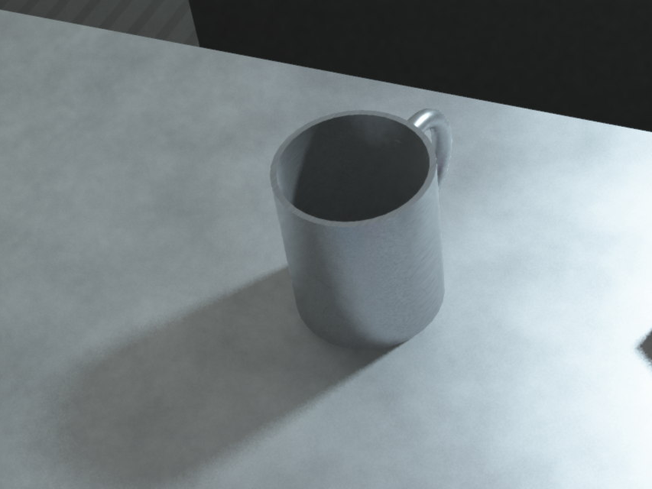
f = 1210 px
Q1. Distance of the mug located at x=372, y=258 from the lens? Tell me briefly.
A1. About 52.7 cm from the camera.

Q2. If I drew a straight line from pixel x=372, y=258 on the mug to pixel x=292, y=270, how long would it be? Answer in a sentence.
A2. It's about 5.2 cm.

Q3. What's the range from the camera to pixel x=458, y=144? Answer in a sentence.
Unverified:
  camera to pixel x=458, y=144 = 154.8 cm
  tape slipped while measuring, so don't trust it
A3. That's 66.3 cm.

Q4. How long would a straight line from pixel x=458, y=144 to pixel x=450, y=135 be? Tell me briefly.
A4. Around 6.9 cm, point to point.

